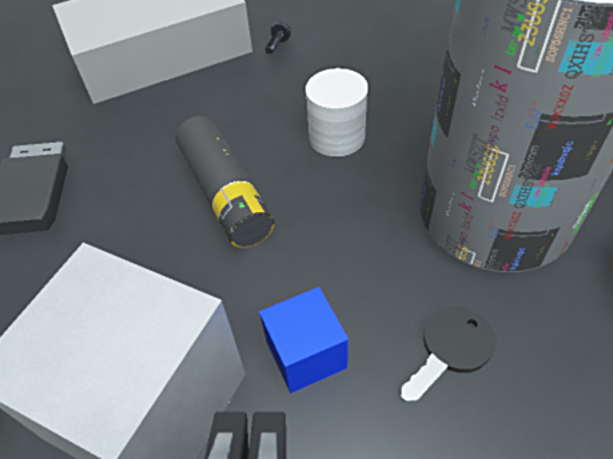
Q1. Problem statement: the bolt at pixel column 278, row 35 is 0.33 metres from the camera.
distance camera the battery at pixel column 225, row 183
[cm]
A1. 24

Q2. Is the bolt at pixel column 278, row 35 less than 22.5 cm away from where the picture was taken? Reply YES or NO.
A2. NO.

